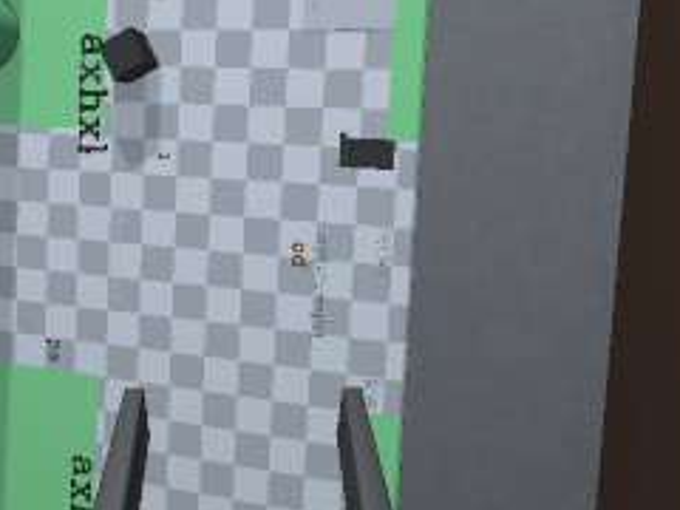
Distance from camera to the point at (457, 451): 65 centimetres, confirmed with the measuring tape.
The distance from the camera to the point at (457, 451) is 65 centimetres.
